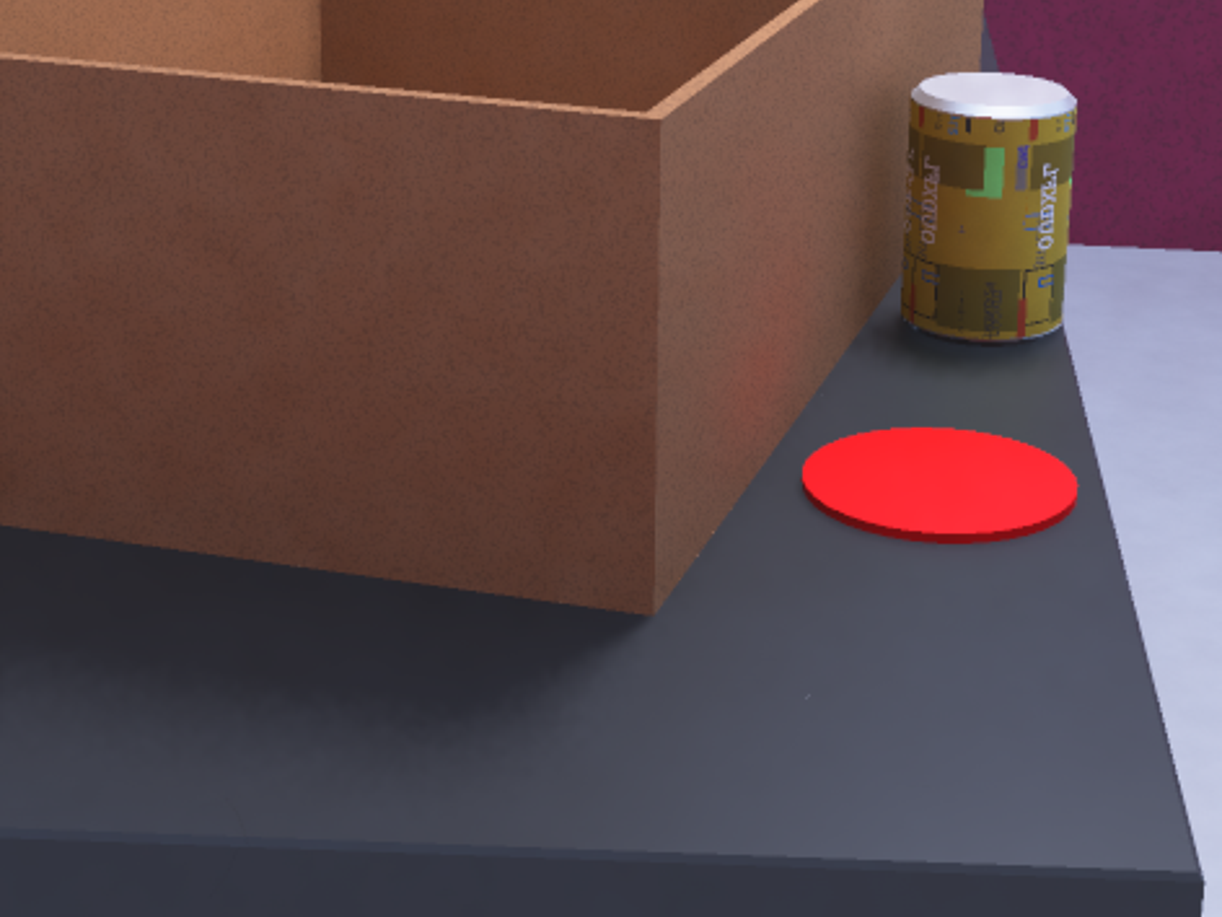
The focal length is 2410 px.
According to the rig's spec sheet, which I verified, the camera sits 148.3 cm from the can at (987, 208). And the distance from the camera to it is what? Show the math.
Distance = 148.3 cm (from the question)
No estimate is needed, so the answer is 148.3 cm.
